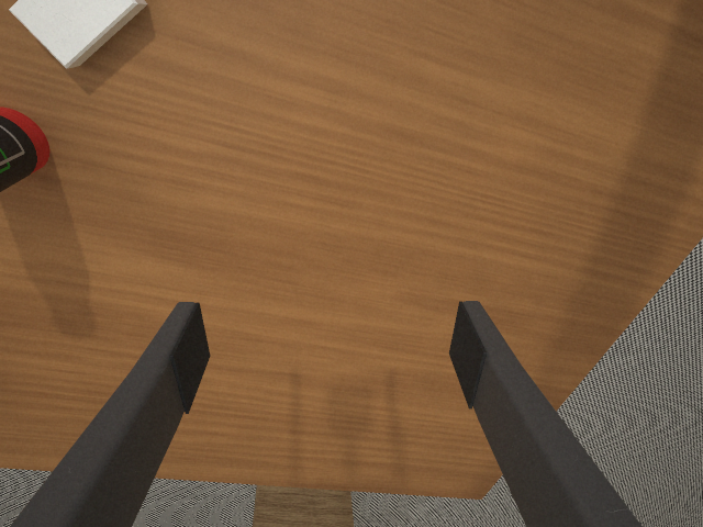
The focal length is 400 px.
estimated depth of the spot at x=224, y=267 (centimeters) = 32.7
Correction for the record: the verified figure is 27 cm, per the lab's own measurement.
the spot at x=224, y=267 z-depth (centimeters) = 27
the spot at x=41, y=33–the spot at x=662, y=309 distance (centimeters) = 138.3
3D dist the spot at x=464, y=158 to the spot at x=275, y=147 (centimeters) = 11.5
